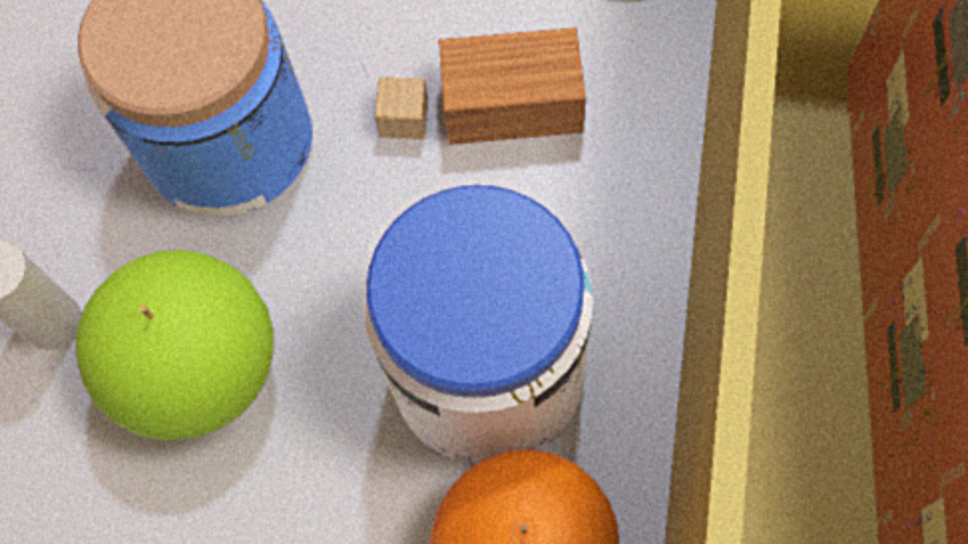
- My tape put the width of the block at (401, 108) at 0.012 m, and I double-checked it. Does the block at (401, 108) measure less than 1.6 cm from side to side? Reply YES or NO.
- YES
